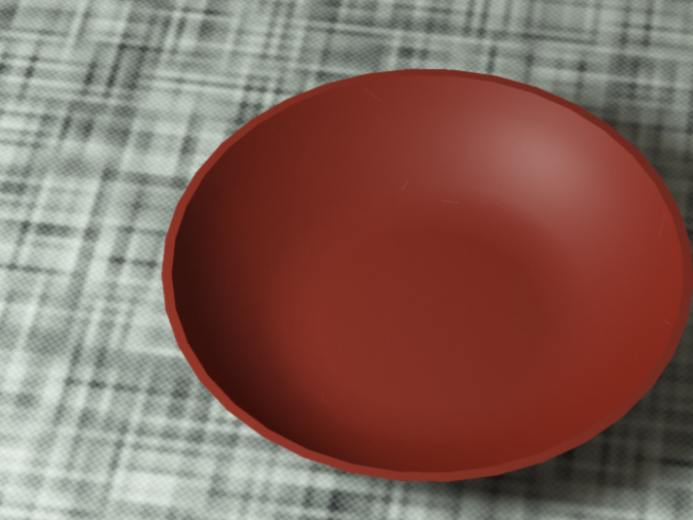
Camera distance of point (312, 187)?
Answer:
The depth is 76 centimeters.
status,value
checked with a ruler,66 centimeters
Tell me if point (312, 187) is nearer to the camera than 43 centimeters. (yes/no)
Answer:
no
